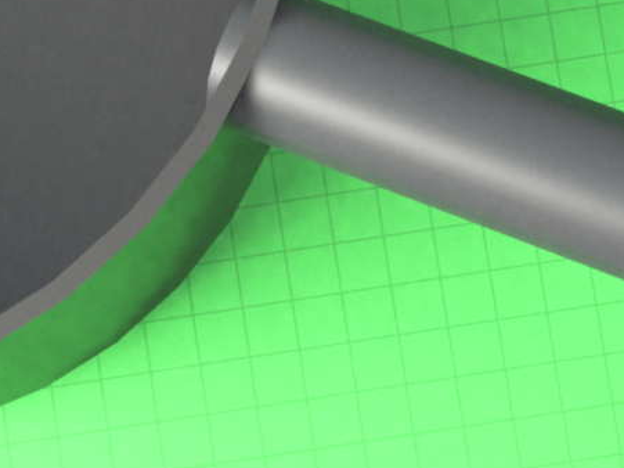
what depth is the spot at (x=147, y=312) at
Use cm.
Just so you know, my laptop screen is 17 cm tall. 47 cm
